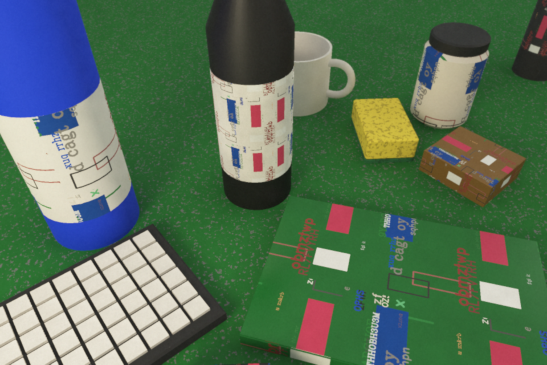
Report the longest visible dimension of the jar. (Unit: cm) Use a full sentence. Along its longest axis, the jar measures 13 centimetres.
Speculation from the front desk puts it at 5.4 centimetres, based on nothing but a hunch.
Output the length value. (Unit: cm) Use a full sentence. The longest visible dimension of the jar is 13 centimetres.
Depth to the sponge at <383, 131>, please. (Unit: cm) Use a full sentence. Seen from the camera, the sponge at <383, 131> lies at a depth of 51.6 centimetres.
